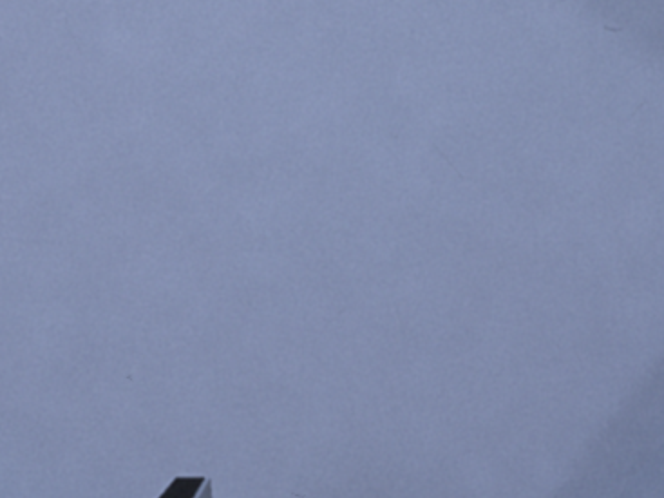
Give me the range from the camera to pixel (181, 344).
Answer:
The camera is separated from pixel (181, 344) by 18 cm.
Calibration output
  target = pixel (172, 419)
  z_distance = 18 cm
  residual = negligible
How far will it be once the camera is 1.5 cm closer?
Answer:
It works out to 16.5 cm.
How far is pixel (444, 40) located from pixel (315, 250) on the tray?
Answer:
The straight-line distance between pixel (315, 250) on the tray and pixel (444, 40) is 4.7 cm.
